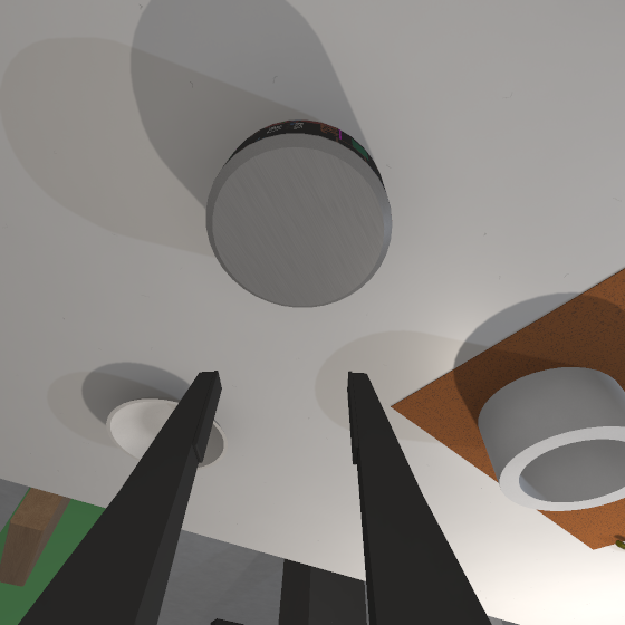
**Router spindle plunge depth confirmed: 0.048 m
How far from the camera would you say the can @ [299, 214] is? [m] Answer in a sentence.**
That's 0.167 m.

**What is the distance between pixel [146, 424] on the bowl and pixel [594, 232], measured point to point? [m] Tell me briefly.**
Estimated: 0.333 m.

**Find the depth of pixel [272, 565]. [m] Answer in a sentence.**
Pixel [272, 565] sits about 2.116 m away.

